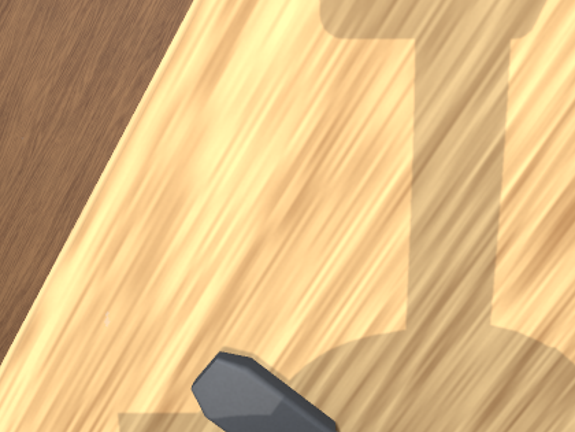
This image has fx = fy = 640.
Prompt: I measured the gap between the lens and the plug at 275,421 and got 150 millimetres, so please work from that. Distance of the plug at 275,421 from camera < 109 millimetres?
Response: no

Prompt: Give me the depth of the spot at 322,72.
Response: 142 millimetres

